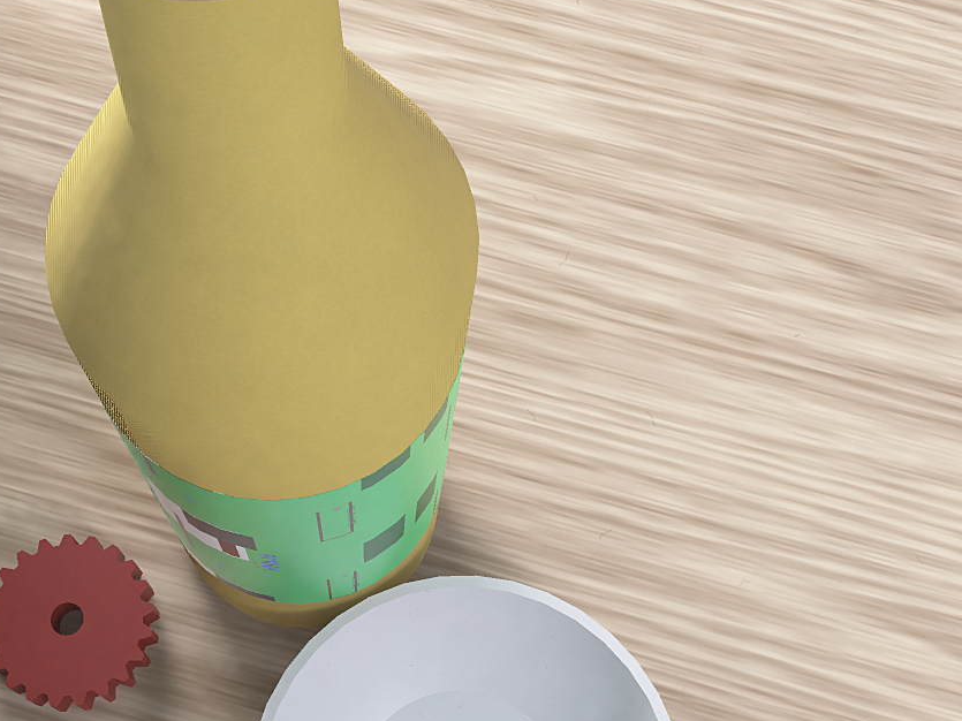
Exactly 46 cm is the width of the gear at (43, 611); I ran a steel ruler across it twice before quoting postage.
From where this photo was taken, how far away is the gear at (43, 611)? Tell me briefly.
The depth is 416 mm.

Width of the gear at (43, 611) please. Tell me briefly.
Roughly 46 mm. The 46 cm figure must have the wrong number or unit.

